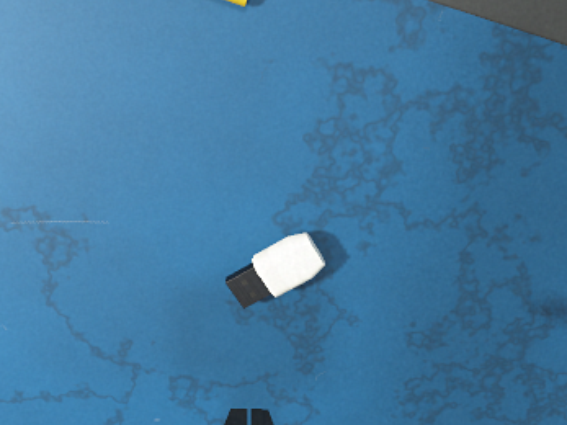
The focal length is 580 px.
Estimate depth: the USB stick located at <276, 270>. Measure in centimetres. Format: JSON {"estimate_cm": 19.2}
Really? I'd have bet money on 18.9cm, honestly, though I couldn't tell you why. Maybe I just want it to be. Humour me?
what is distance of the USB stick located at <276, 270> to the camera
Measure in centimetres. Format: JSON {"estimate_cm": 19.2}
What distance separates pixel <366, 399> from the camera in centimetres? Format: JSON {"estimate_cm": 22.4}
